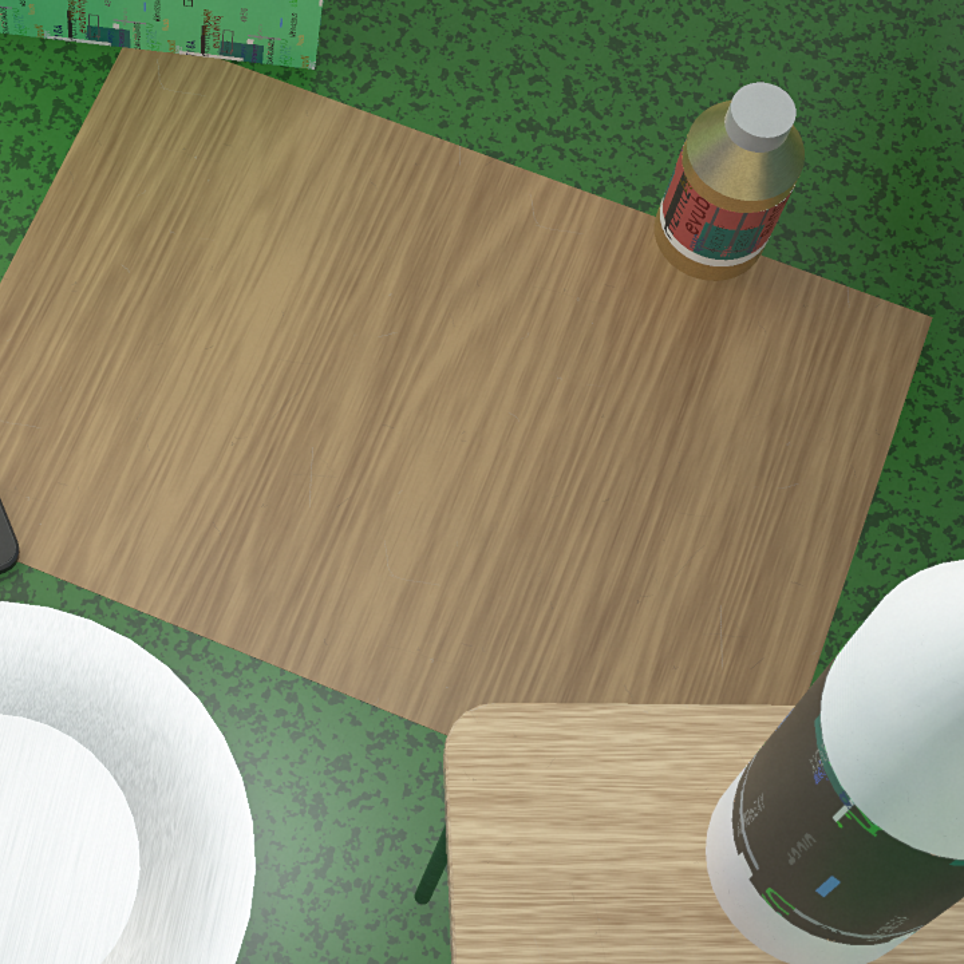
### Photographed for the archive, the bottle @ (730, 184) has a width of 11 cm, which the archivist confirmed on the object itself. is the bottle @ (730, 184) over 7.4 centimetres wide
Yes

